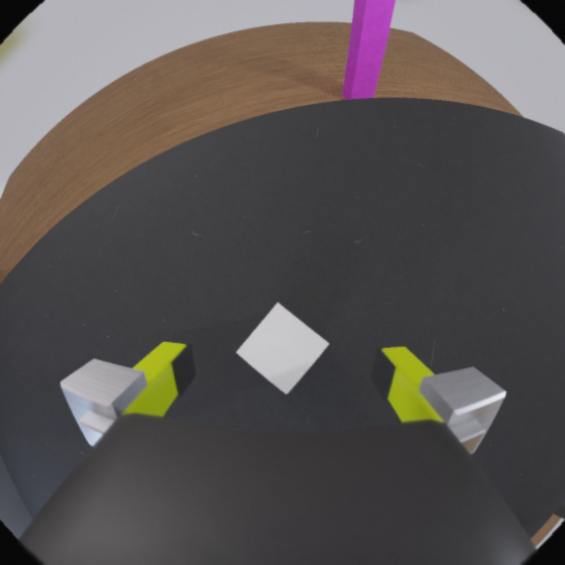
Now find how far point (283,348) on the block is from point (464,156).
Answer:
275 millimeters
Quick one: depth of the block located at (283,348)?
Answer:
107 millimeters
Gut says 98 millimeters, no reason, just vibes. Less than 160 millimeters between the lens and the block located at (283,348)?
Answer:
Yes
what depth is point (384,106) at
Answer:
193 millimeters
